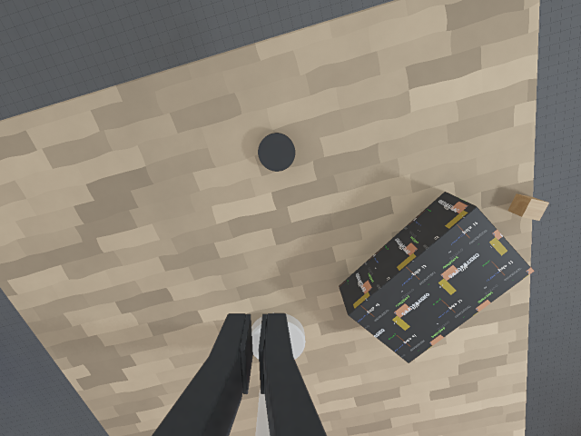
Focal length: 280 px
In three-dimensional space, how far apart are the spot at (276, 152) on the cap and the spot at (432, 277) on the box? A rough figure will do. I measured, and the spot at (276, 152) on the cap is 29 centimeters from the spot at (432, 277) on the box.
29 centimeters.
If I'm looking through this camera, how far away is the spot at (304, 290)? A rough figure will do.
Around 51 centimeters.
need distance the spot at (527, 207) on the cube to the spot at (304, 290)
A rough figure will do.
Around 37 centimeters.
